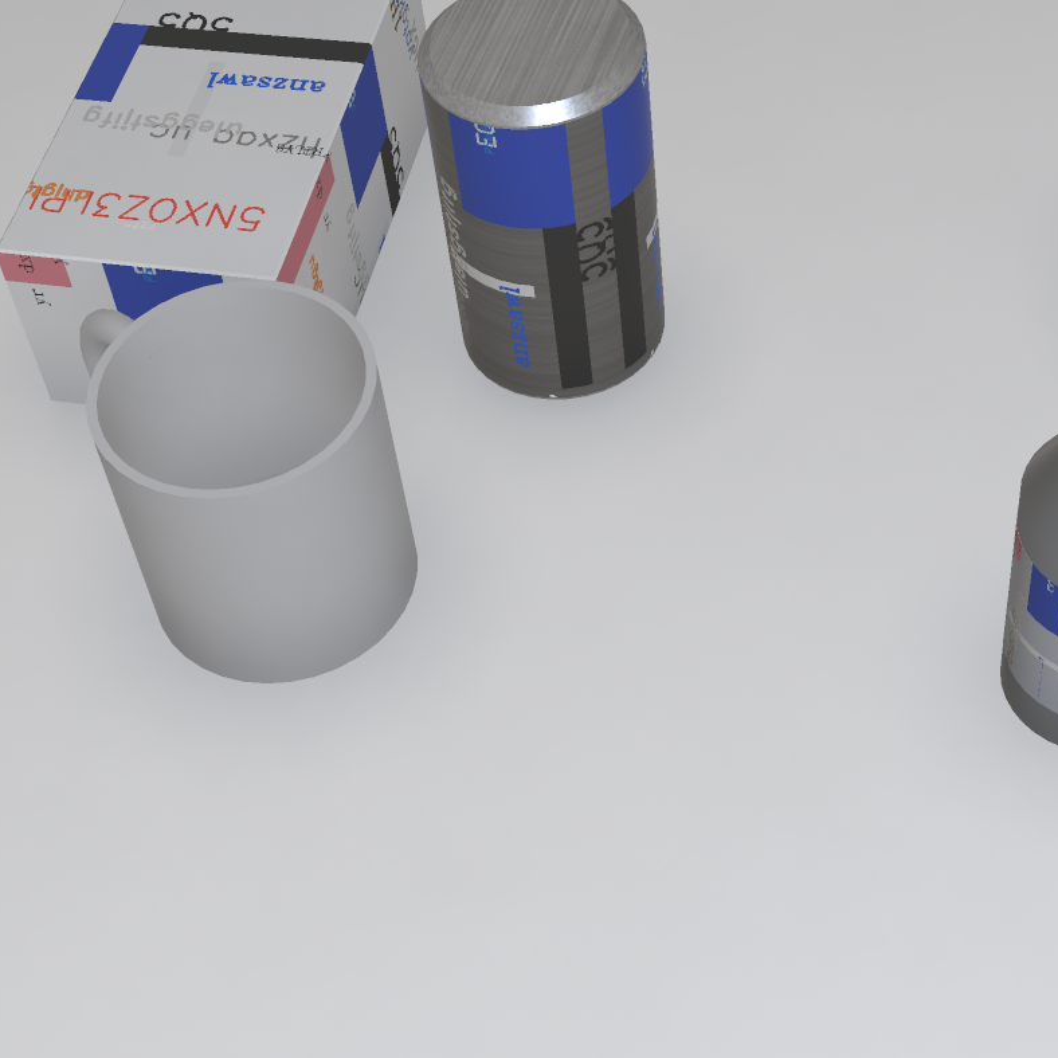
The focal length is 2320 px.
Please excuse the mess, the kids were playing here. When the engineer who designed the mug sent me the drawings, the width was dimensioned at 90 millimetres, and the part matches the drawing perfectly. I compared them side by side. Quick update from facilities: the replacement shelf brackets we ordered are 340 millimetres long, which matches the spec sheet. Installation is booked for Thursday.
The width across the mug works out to 90 millimetres.
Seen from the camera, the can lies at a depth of 771 millimetres.
